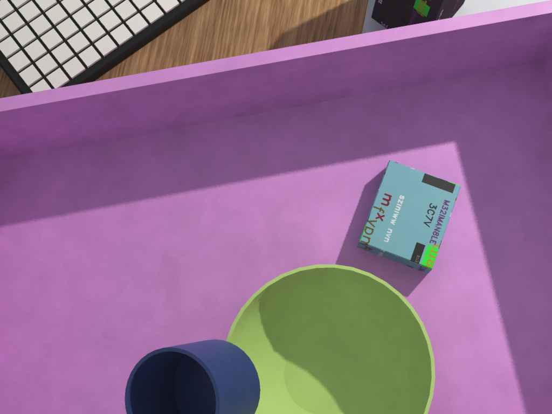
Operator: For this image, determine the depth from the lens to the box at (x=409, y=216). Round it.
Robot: 85 centimeters
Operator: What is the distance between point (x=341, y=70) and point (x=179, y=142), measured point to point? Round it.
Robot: 17 centimeters
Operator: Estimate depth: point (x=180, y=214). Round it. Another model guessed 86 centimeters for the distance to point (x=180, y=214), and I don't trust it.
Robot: 87 centimeters
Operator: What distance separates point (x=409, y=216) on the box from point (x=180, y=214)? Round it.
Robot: 22 centimeters
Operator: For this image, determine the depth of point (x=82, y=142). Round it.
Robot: 88 centimeters
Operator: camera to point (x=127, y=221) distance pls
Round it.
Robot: 87 centimeters
